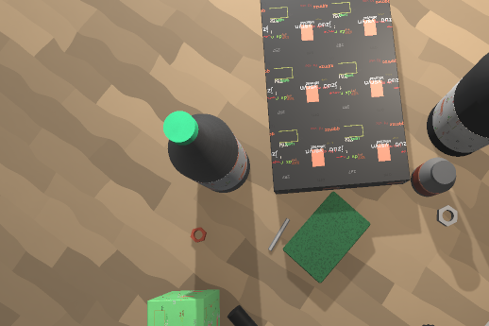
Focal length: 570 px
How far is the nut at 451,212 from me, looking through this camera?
31.6 in
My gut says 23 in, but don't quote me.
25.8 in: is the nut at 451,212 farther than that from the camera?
Yes
